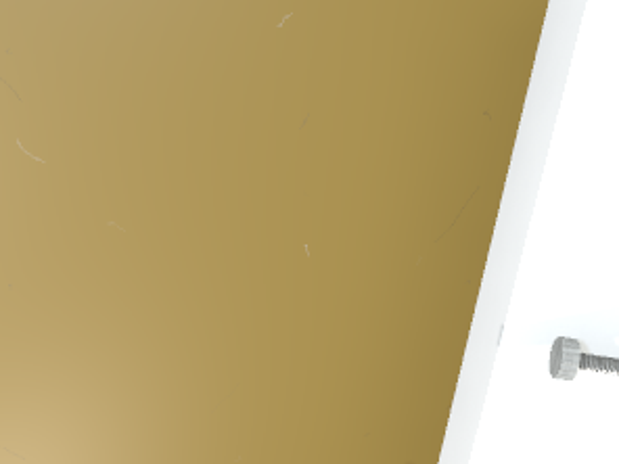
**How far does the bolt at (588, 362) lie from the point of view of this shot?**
16.4 centimeters

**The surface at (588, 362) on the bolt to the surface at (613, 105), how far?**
5.6 centimeters

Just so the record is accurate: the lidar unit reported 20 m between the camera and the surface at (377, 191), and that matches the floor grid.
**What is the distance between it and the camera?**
That 20 m doesn't fit this picture. I'd estimate 20.4 centimeters.

